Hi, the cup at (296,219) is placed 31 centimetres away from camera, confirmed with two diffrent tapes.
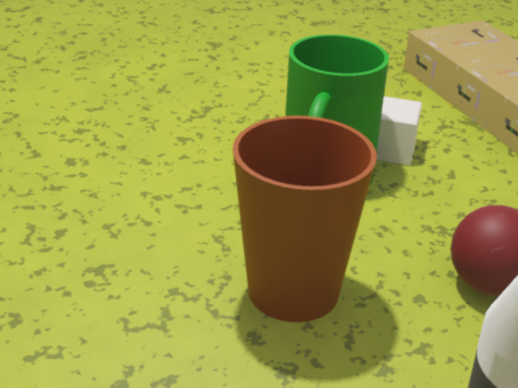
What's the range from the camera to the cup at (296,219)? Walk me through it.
Distance from the camera ≈ 31.0 cm (as stated)
No estimate is needed, so the answer is 31.0 cm.
